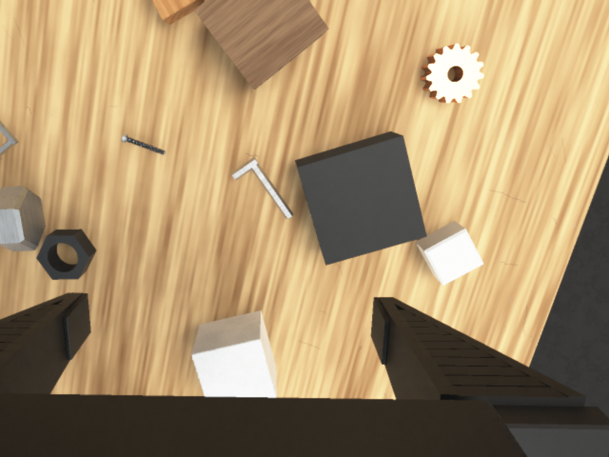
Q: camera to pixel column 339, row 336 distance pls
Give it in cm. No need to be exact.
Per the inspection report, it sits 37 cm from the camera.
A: That's 37 cm.
